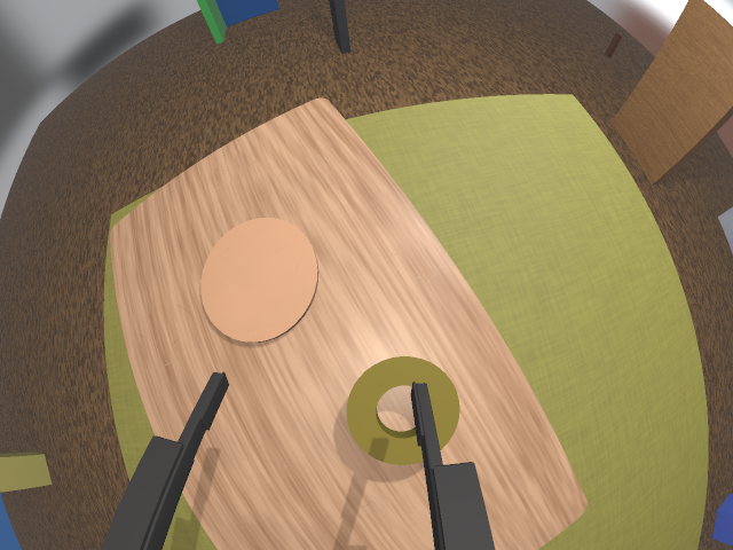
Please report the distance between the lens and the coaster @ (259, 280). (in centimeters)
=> ~20.3 centimeters
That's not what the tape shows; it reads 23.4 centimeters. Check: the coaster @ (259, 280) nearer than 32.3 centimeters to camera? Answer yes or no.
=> Yes
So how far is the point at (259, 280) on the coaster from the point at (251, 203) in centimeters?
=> ~8 centimeters
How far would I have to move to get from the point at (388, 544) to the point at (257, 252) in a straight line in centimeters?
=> ~26.8 centimeters
